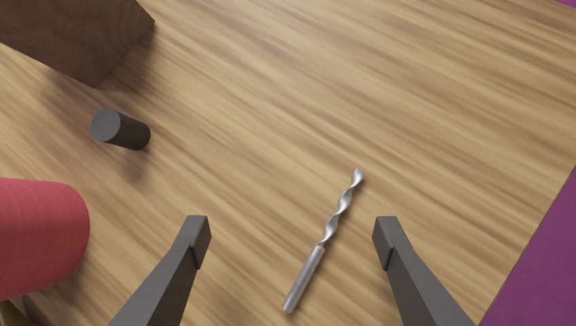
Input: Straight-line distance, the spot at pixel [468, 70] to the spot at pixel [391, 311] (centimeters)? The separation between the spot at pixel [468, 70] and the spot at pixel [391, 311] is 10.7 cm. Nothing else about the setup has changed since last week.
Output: 10.7 cm
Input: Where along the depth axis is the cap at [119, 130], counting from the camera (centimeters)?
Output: 11 cm
